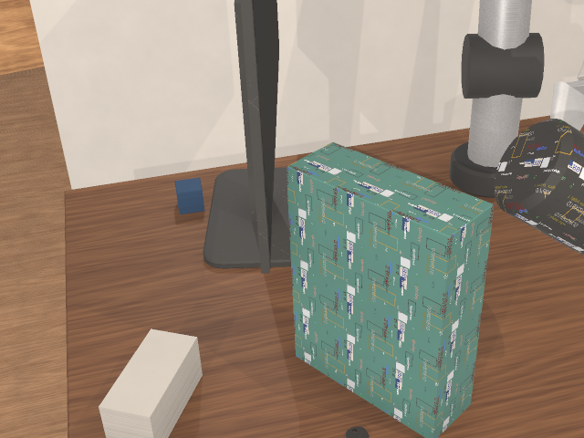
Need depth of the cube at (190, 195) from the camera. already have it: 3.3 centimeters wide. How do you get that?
Physical size = 3.3 cm (your figure)
Endpoints: (177, 197), (202, 194)
Size in pixels = sqrt((202 - 177)^2 + (197 - 194)^2) = 25 px
Focal length ≈ 780 px
Distance = focal length * physical size / size in pixels = 780 * 3.3 / 25 = 103.0 cm
